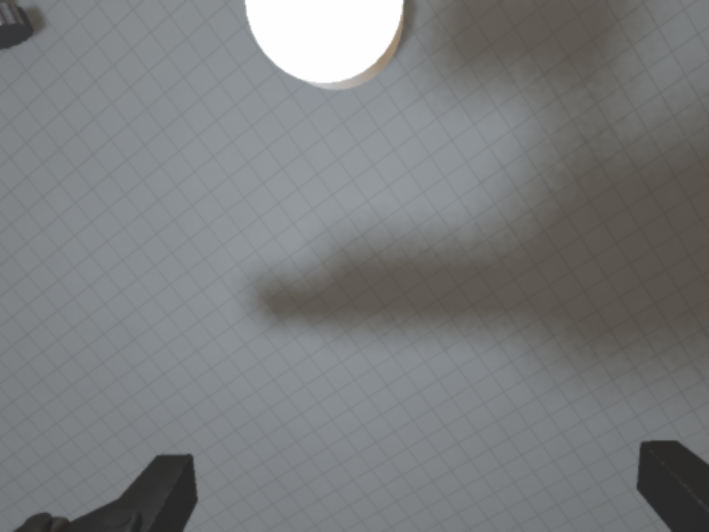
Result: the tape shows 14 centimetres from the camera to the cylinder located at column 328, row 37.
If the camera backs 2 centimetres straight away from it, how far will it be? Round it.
16 centimetres
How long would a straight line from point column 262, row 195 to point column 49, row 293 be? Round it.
9 centimetres
